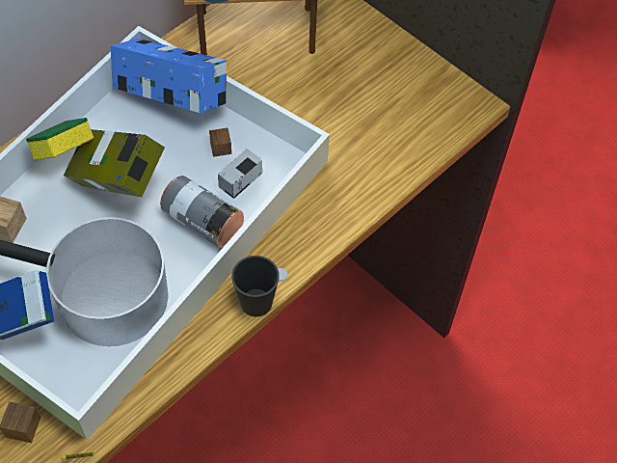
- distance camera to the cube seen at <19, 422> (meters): 1.4
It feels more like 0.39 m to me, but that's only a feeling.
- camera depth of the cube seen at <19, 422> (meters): 1.4
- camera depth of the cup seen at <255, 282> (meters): 1.55
